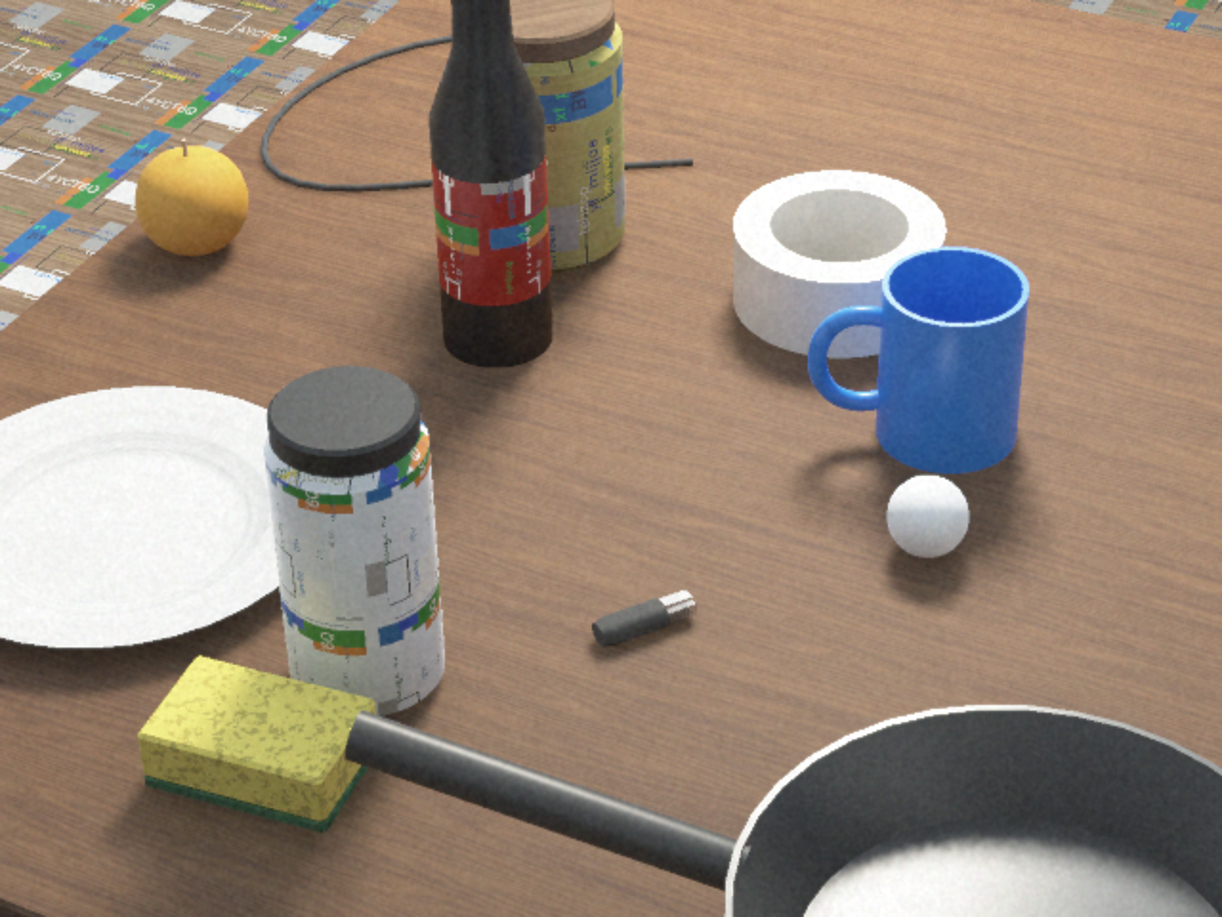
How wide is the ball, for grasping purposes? 0.04 m
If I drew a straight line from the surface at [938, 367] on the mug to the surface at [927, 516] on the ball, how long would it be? 0.08 m
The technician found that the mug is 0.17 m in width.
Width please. 0.17 m
